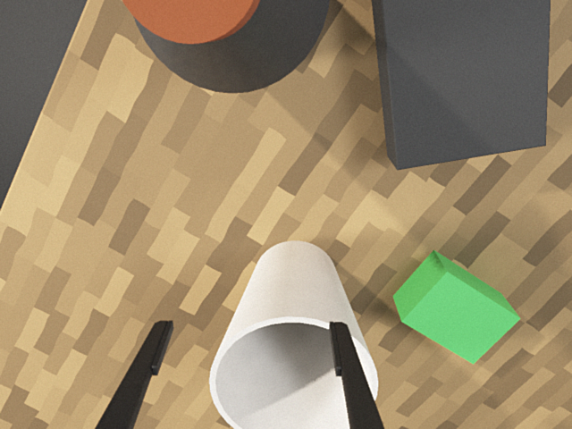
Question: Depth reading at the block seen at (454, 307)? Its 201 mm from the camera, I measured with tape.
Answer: No need to estimate: it's 201 mm.

